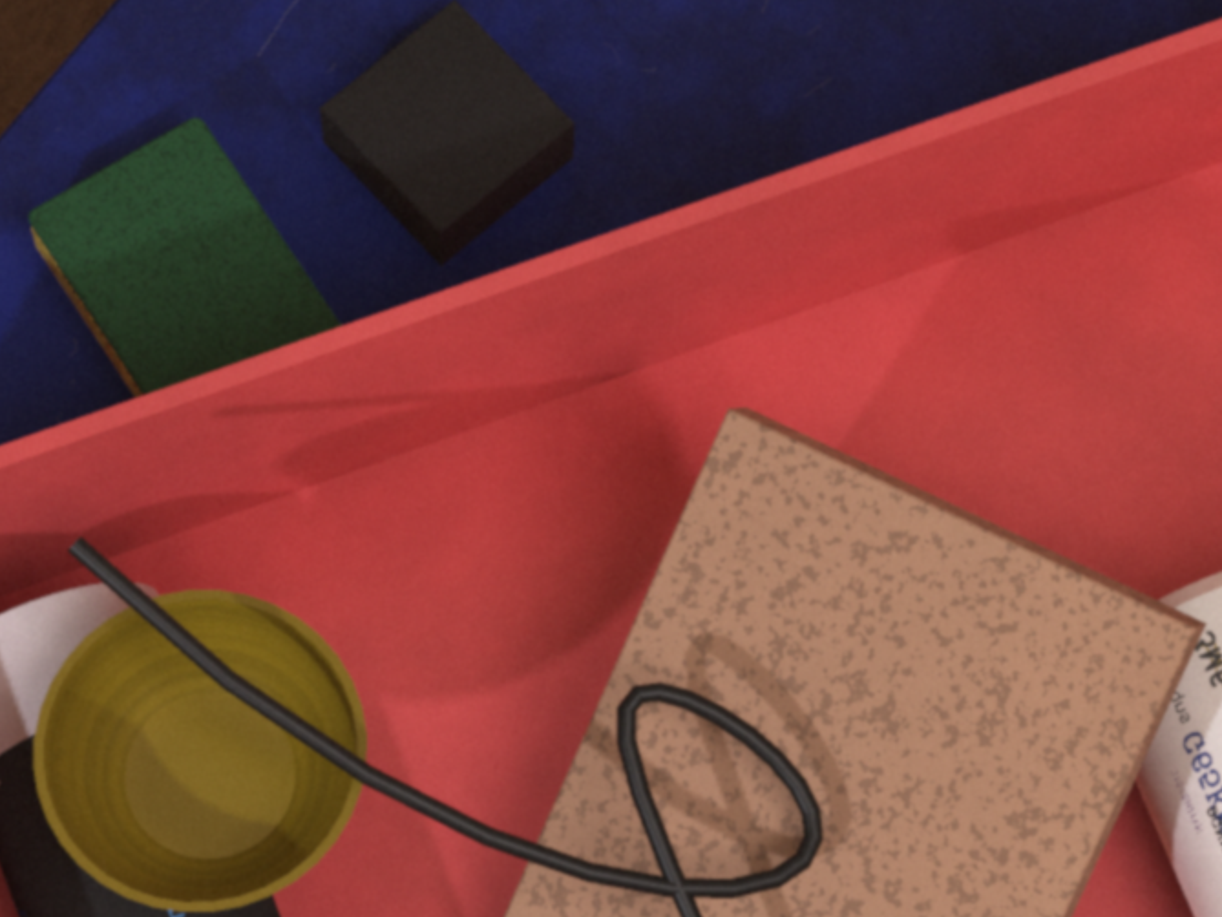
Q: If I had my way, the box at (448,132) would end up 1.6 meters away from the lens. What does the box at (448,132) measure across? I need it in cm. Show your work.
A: Depth ≈ 158.4 cm
Edges: (376, 198), (518, 64)
Size in pixels = √((518 − 376)² + (198 − 64)²) = 195 px
Focal length ≈ 4720 px
Physical size = depth × size in pixels / focal length = 158.4 × 195 / 4720 = 6.5 cm
